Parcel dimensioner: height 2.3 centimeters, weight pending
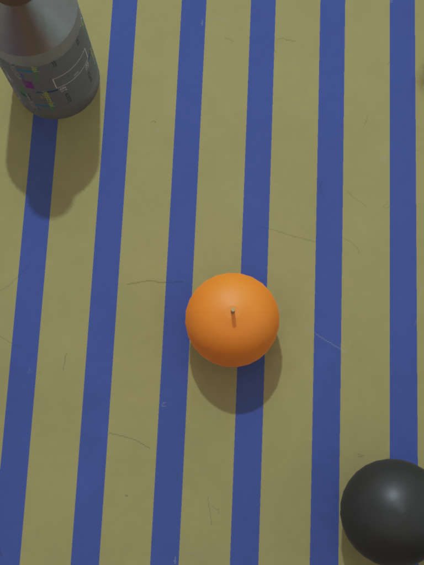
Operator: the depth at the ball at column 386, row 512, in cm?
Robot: 49.1 centimeters
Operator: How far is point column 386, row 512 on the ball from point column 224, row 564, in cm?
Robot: 11.9 centimeters
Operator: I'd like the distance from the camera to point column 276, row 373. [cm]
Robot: 57.2 centimeters
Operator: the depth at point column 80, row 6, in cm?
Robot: 63 centimeters
